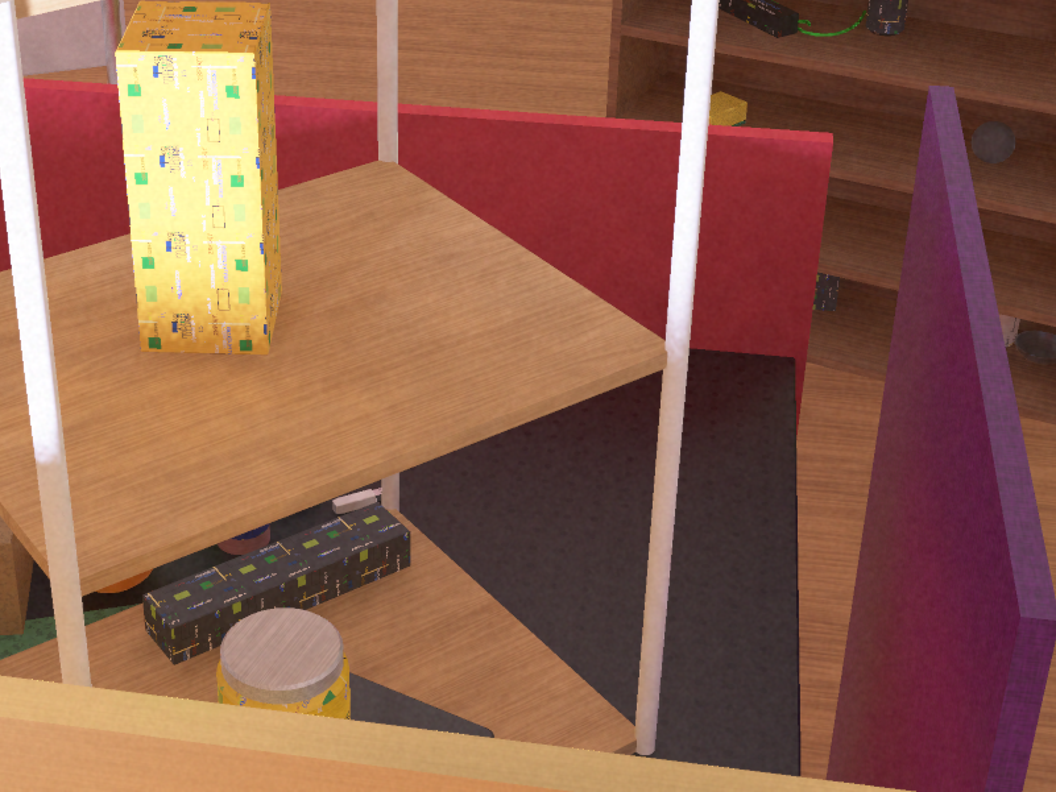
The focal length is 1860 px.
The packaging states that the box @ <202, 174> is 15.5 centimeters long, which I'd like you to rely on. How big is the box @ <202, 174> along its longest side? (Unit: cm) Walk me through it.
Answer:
Actual size = 15.5 cm (as stated)
Answer: 15.5 cm
